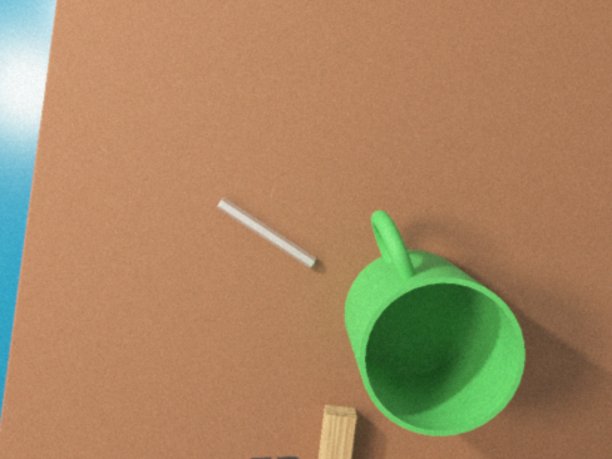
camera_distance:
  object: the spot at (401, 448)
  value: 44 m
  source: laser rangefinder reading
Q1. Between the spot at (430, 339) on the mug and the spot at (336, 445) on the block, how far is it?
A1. 9.5 centimetres.

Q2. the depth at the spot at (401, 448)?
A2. 44 m can't be right. It looks like about 44 centimetres.

